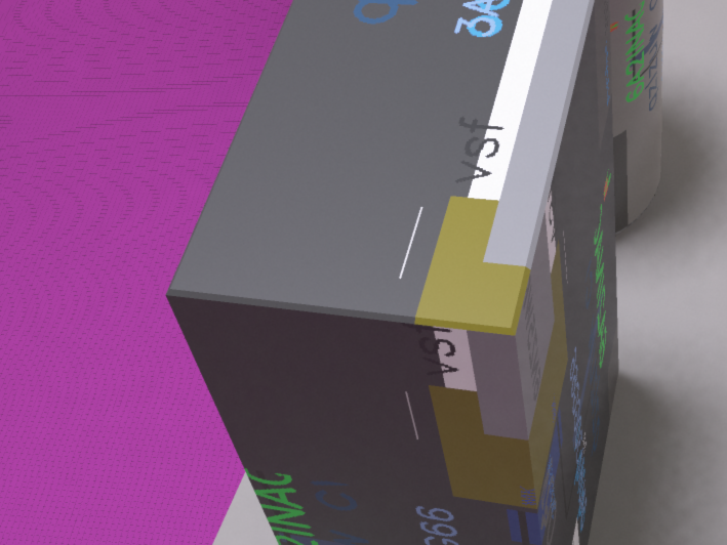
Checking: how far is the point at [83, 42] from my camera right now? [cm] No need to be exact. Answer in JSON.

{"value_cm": 242}

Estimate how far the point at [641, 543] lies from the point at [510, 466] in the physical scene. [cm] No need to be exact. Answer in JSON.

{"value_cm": 12}

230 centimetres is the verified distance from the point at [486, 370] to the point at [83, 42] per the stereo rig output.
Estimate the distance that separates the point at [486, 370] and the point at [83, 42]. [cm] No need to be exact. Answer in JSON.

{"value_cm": 230}

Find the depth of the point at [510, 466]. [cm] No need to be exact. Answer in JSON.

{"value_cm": 24}

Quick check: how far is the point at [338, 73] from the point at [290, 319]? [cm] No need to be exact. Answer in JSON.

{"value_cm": 5}

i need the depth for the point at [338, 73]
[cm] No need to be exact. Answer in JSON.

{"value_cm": 25}

